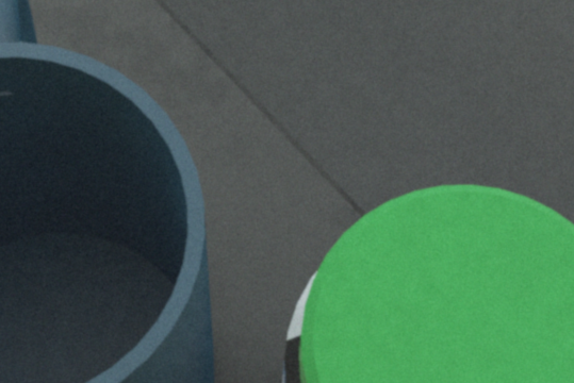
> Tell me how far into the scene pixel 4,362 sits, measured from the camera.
399 millimetres.
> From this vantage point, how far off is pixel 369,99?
1345 millimetres.
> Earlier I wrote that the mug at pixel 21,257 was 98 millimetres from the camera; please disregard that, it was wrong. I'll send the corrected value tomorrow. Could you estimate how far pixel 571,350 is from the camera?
300 millimetres.
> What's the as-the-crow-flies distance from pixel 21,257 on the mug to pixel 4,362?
25 millimetres.
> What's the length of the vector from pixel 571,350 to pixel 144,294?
134 millimetres.
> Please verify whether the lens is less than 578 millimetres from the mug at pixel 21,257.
Yes.
